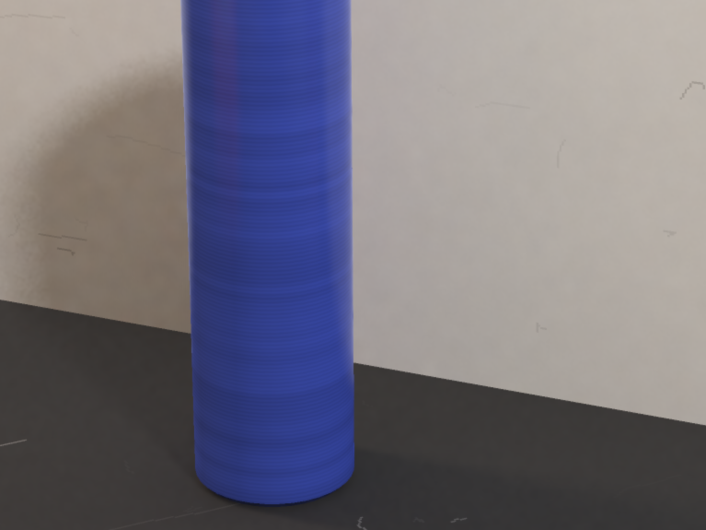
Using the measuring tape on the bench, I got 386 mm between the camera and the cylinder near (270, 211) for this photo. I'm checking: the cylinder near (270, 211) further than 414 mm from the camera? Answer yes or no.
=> No.
